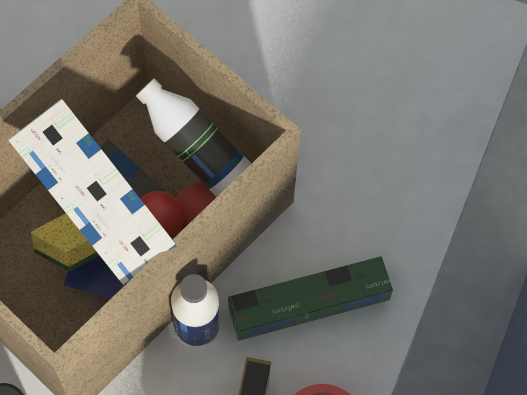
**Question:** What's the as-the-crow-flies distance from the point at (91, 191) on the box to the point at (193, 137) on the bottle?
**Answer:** 0.16 m

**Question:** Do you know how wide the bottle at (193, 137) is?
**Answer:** 0.06 m

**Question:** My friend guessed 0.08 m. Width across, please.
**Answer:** 0.06 m

